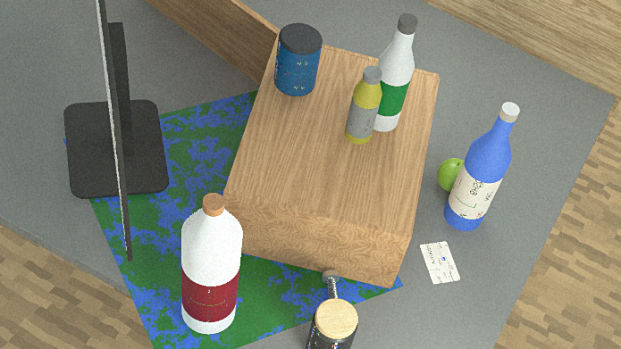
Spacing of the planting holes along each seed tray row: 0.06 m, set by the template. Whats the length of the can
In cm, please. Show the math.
Distance ≈ 149.5 cm
Opposite edges: (293, 96), (302, 23)
Size in pixels = √((302 − 293)² + (96 − 23)²) = 74 px
Focal length ≈ 870 px
Real size = distance × size in pixels ÷ focal length = 149.5 × 74 ÷ 870 = 12.7 cm
